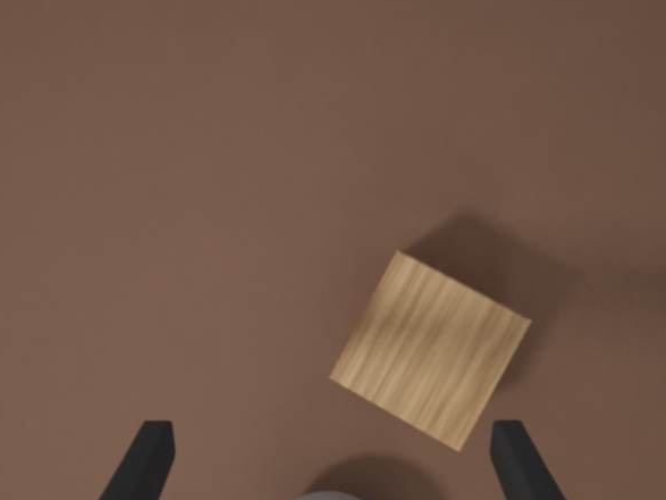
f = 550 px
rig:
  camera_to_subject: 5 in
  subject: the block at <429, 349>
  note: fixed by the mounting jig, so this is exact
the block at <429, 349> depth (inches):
5
